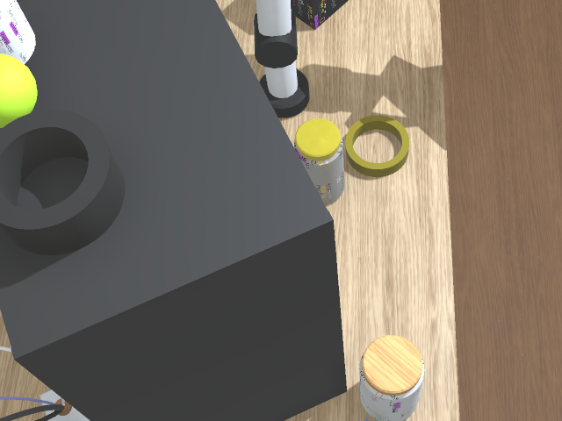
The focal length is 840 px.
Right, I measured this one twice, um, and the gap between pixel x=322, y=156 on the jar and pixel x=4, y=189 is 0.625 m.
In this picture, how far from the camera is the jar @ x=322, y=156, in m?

1.319

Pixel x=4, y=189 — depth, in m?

0.789

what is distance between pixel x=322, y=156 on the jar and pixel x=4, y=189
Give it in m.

0.625

